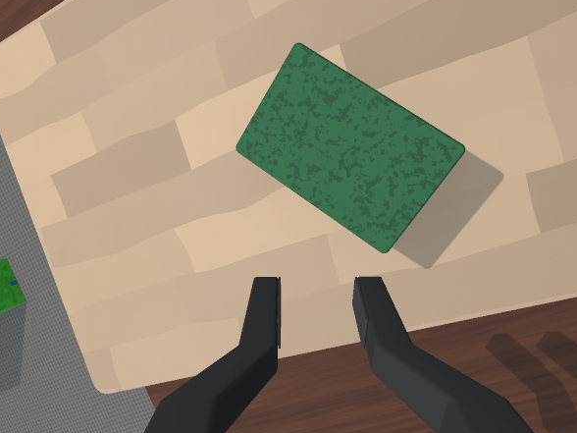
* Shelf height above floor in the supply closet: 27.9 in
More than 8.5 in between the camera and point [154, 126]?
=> yes
